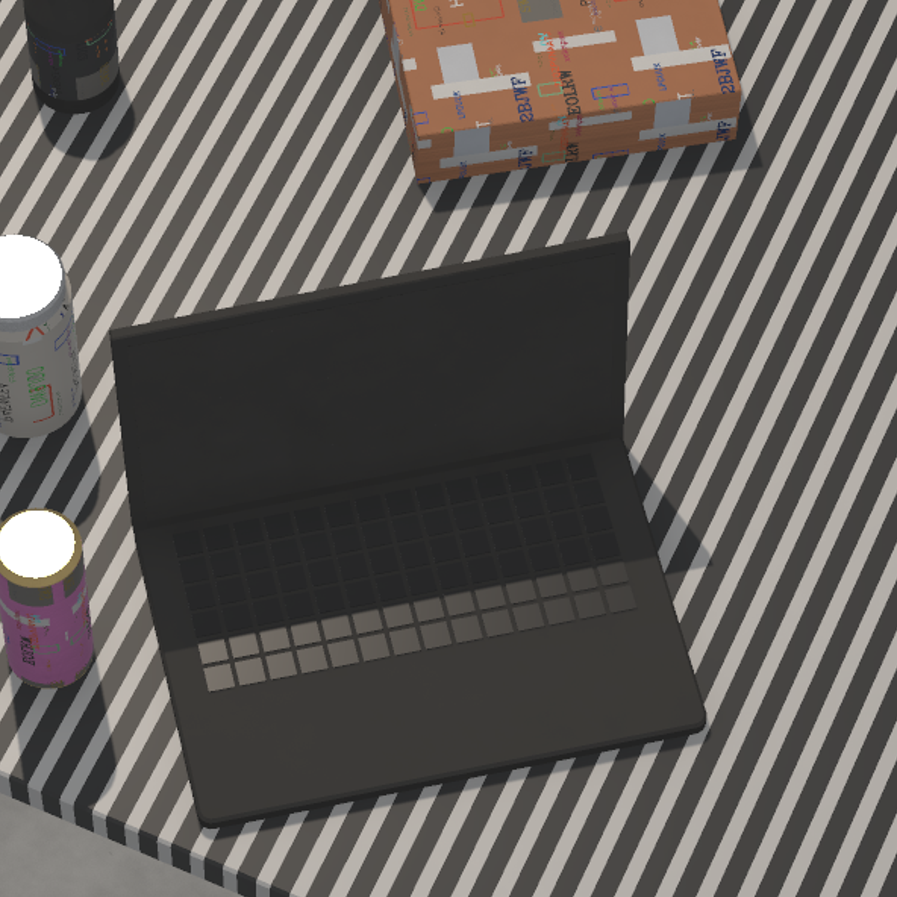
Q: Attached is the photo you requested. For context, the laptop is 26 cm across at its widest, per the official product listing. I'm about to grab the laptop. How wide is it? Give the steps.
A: Physical size ≈ 26.0 cm, as given
No estimate is needed, so the answer is 26.0 cm.
